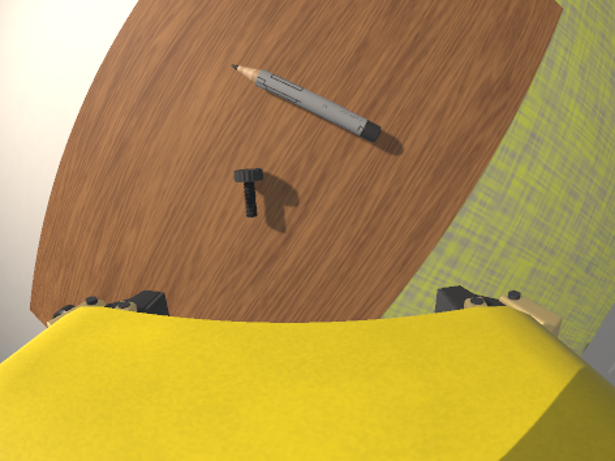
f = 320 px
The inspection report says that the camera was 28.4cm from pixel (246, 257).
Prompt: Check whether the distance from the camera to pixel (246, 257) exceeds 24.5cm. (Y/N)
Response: Y.

